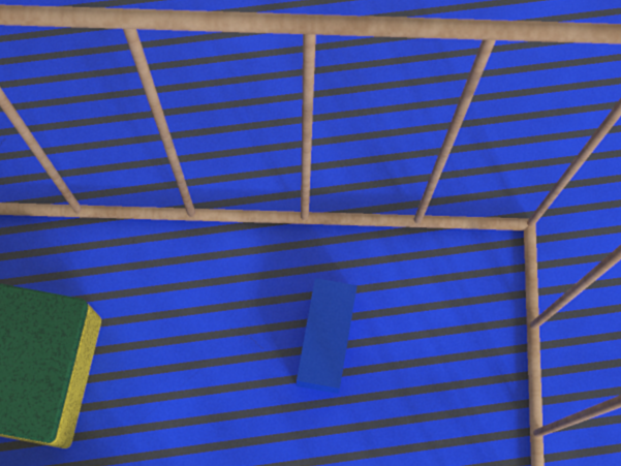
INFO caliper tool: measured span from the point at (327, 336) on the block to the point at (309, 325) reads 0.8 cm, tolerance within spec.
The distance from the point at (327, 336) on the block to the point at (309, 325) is 0.8 cm.
